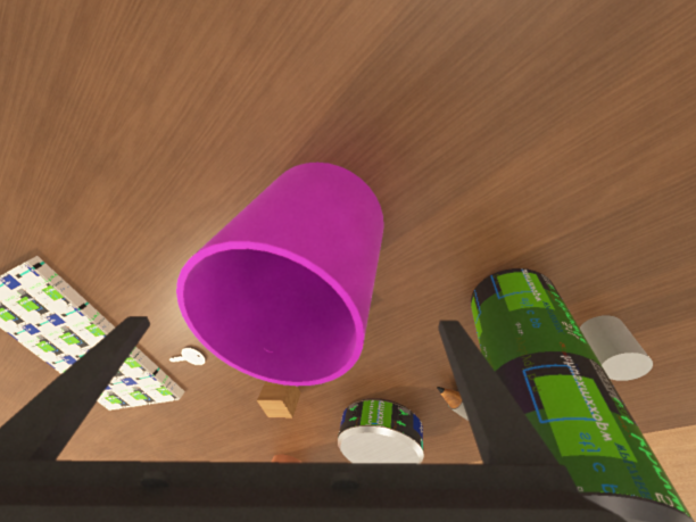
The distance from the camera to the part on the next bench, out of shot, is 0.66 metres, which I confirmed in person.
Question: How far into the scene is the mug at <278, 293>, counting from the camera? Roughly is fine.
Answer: The depth is 0.2 metres.

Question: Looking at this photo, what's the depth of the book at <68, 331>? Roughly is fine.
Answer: Around 0.33 metres.

